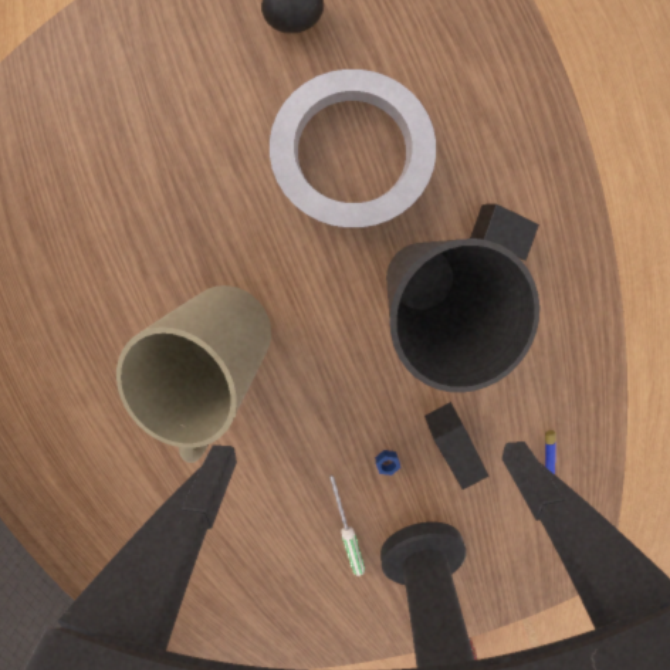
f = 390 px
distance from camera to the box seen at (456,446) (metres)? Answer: 0.276 m
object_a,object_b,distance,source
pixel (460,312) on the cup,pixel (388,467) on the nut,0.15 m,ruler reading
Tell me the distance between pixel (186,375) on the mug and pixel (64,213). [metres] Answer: 0.172 m
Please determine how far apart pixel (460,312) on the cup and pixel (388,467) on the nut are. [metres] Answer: 0.15 m
